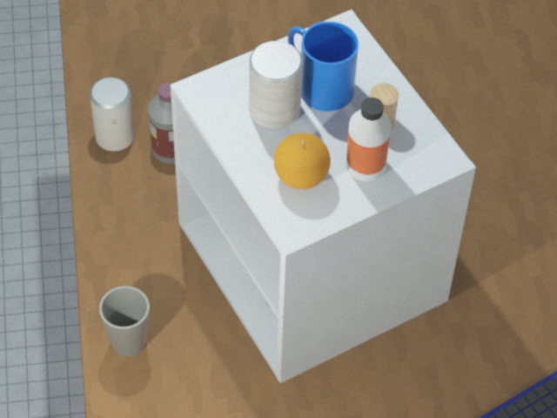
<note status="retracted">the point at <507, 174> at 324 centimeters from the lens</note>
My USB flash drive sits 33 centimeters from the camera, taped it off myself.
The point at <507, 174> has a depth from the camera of 255 centimeters.
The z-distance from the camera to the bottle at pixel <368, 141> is 202 centimeters.
